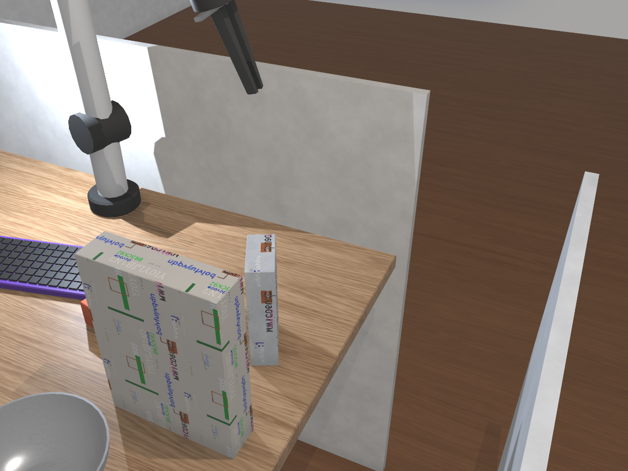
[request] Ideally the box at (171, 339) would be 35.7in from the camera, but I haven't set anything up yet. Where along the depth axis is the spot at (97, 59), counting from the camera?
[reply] 44.6in.
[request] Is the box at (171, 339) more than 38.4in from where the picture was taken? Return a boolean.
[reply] False
